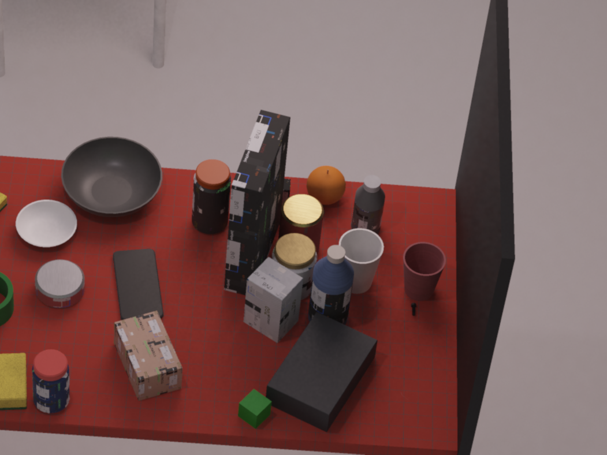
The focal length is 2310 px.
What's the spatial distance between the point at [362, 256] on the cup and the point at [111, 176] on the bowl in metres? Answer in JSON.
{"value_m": 0.49}
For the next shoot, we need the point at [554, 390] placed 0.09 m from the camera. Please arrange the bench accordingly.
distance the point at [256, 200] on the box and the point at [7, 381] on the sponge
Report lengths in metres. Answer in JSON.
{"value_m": 0.51}
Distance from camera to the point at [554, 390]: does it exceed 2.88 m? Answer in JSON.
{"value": true}
